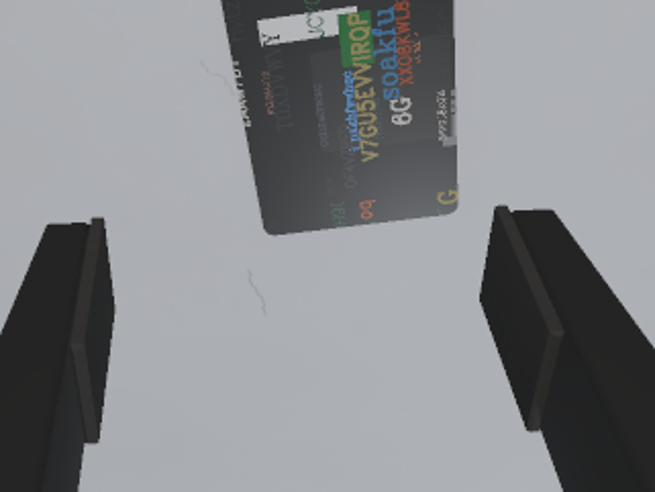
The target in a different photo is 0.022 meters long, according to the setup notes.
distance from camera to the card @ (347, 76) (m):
0.227
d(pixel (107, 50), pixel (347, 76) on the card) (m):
0.06
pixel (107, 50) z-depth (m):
0.217
